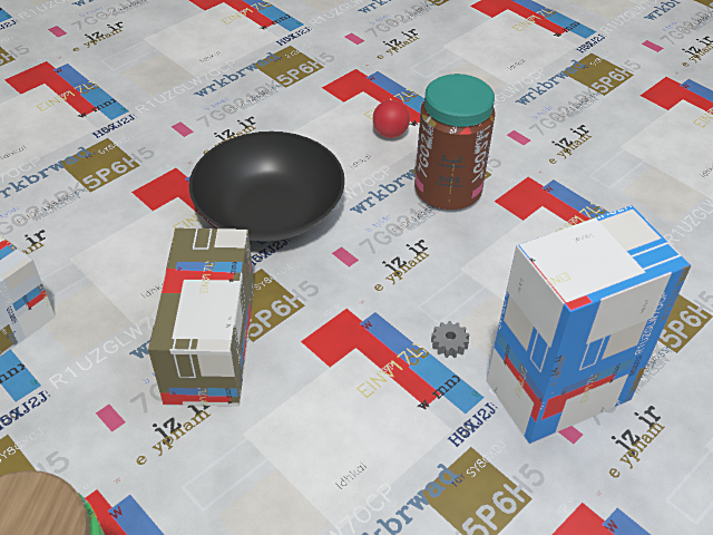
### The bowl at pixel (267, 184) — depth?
~862 mm

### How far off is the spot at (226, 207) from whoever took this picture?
~836 mm

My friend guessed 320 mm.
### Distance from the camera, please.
~836 mm

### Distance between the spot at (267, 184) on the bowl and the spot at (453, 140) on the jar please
~198 mm

